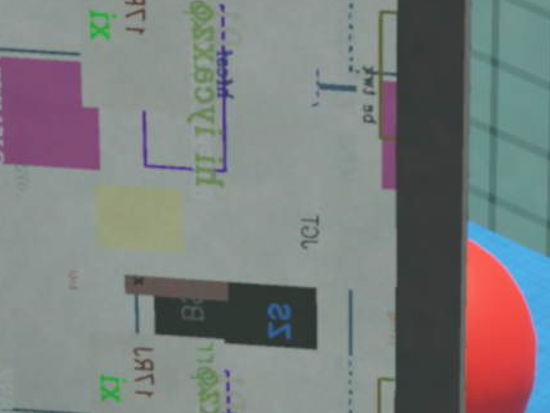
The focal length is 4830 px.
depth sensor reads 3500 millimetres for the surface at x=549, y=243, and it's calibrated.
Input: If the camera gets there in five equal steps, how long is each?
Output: 700 millimetres
